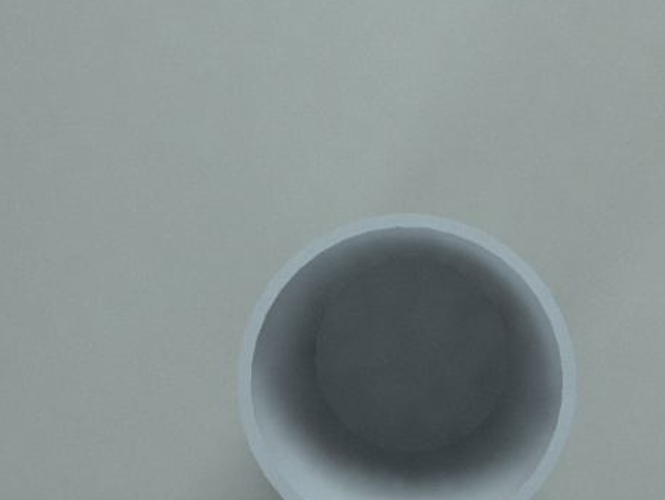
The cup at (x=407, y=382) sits 41.1 inches from the camera.
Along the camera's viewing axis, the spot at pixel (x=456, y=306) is 41 inches out.
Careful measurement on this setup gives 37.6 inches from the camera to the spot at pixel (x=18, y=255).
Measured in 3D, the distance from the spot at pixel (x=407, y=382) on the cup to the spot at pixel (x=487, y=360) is 0.7 inches.
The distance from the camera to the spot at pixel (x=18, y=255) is 37.6 inches.
